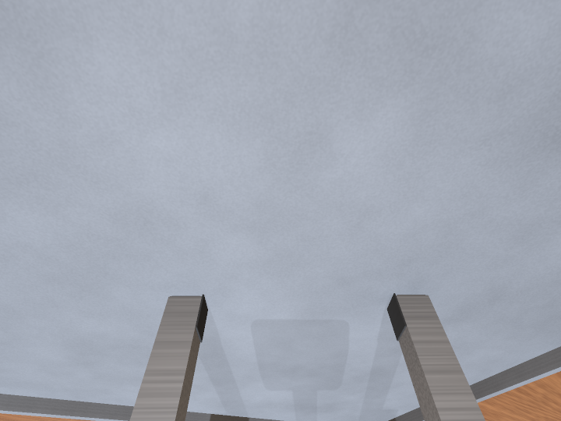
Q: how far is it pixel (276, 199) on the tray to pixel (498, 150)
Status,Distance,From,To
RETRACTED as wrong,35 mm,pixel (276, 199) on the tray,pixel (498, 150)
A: About 62 mm.
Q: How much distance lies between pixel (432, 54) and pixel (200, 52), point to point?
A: About 49 mm.
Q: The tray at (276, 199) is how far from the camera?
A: About 89 mm.
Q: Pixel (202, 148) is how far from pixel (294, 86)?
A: About 28 mm.
